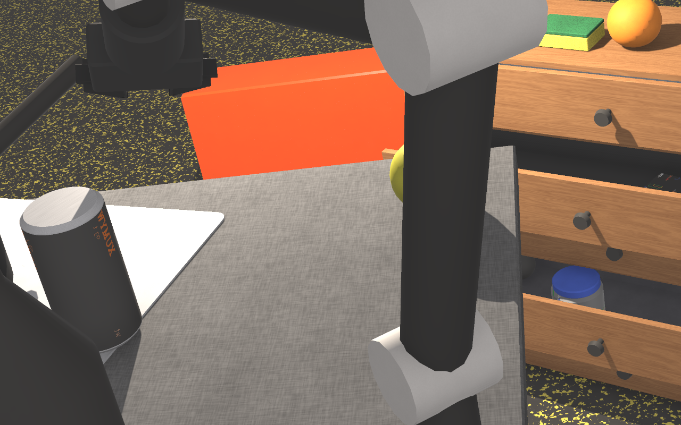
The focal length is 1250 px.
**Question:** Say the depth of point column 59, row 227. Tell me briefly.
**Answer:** That's 0.932 meters.

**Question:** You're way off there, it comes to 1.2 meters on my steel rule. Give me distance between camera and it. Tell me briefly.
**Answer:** It's 1.2 meters.

